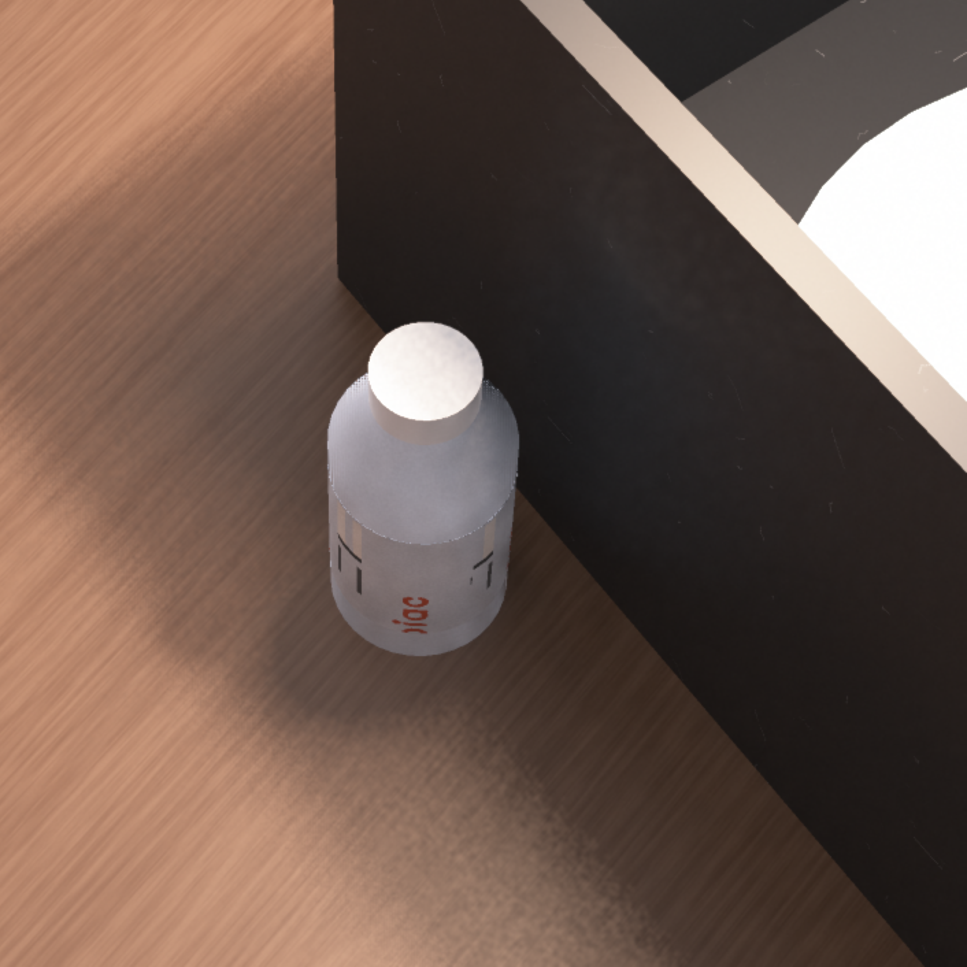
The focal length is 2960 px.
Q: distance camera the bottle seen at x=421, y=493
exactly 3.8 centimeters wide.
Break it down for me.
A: True span = 3.8 cm (your figure)
Edges: (329, 488), (514, 488)
Span in pixels = 514 - 329 = 185 px
Distance from the camera = focal length * true span / span in pixels = 2960 * 3.8 / 185 = 60.8 cm
